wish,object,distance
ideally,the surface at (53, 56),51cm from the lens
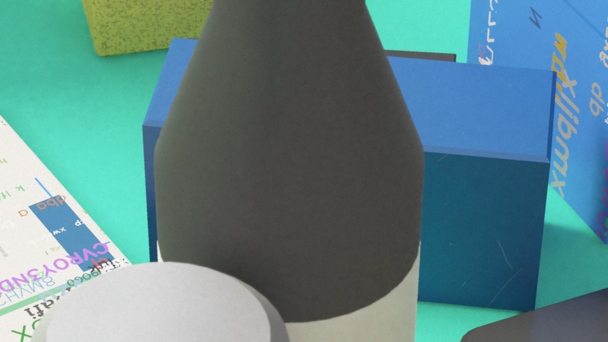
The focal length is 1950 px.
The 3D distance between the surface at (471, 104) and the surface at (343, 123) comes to 18.1cm.
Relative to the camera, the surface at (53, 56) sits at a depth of 70.2cm.
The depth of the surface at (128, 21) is 69.2cm.
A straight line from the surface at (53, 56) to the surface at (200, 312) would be 32cm long.
